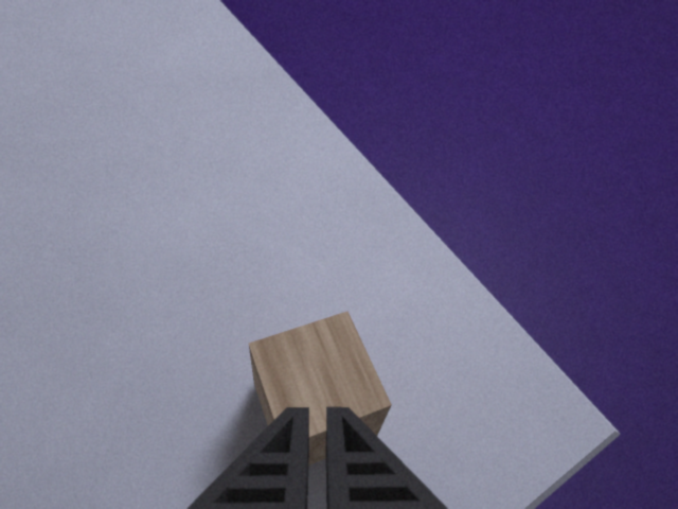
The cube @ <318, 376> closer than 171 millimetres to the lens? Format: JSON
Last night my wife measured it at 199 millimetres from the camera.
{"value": false}

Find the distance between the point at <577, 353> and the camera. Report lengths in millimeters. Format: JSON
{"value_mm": 1487}

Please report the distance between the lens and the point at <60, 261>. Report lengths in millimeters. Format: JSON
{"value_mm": 267}

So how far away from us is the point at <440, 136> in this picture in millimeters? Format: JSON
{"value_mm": 1952}

